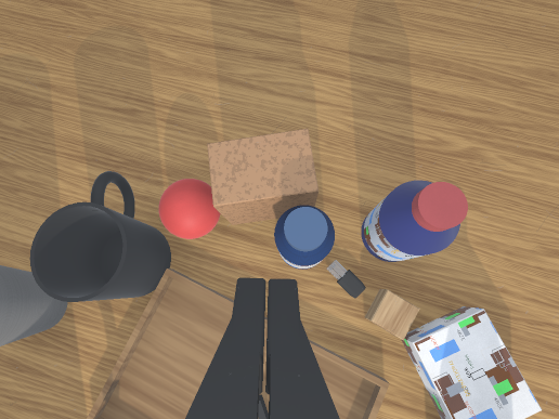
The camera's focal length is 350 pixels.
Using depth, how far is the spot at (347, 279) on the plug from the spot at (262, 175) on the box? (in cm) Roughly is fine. 13
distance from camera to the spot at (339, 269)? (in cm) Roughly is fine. 33
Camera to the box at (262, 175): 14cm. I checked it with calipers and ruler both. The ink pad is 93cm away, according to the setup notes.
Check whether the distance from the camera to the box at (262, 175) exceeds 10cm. yes
